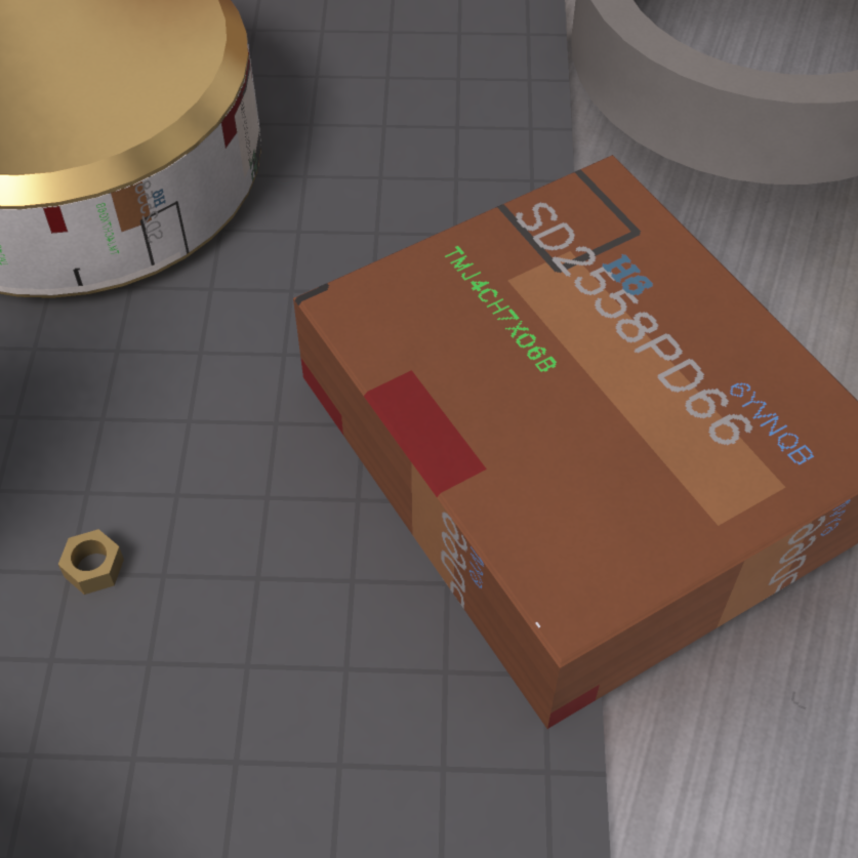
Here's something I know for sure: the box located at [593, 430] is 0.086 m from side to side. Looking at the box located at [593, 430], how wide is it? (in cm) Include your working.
Actual size ≈ 8.6 cm (given)
No estimate is needed, so the answer is 8.6 cm.
